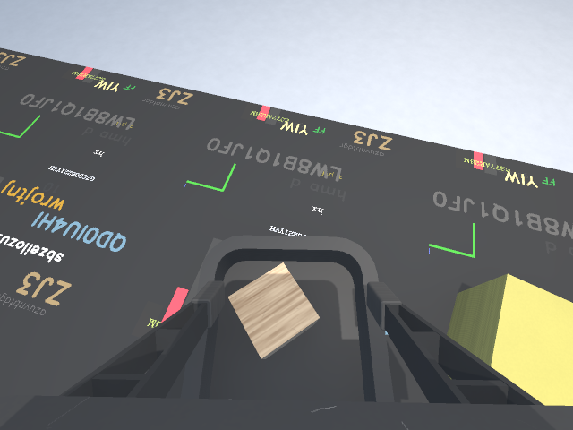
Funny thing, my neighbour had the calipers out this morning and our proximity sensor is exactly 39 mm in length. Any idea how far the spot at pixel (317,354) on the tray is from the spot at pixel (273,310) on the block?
43 mm
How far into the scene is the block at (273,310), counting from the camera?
132 mm
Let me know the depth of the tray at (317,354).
152 mm
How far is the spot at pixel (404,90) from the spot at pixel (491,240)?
1415 mm
